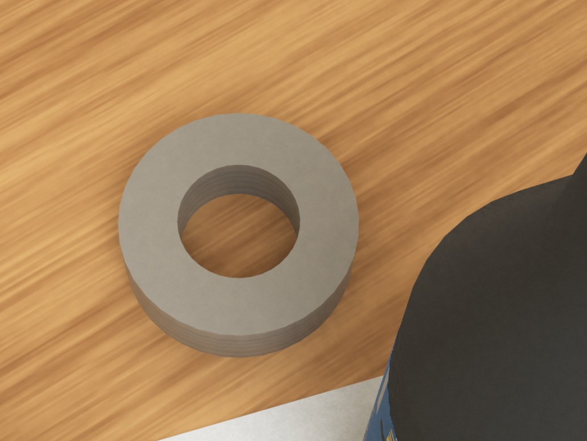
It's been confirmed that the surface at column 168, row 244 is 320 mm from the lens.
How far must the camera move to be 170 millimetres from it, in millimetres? 150 millimetres.
